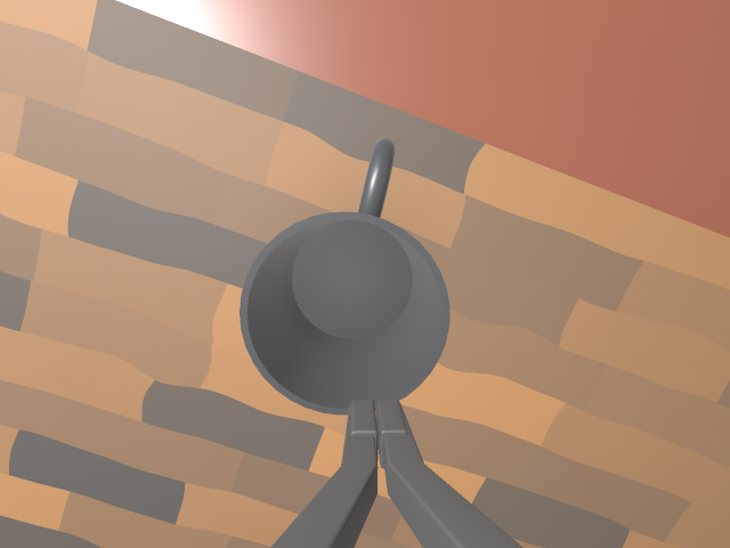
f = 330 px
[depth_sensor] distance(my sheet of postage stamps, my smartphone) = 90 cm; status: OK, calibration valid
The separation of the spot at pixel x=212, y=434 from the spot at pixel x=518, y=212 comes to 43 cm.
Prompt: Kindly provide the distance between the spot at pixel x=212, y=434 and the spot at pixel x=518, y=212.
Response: 43 cm.

